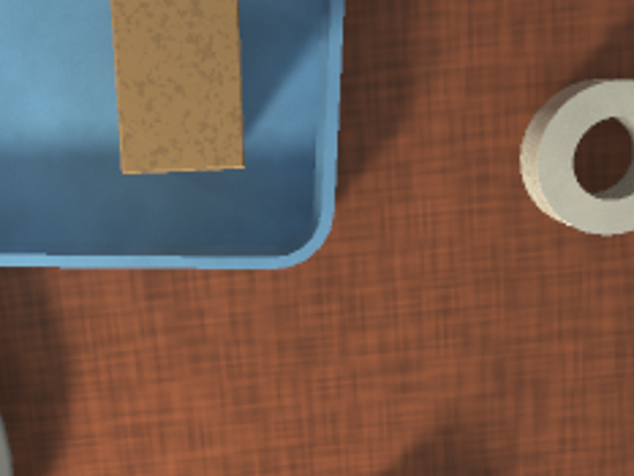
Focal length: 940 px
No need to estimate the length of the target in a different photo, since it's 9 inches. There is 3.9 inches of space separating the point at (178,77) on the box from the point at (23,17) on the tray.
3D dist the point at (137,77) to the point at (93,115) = 2.8 inches
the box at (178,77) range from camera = 14.4 inches
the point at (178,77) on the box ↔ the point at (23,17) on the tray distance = 3.9 inches
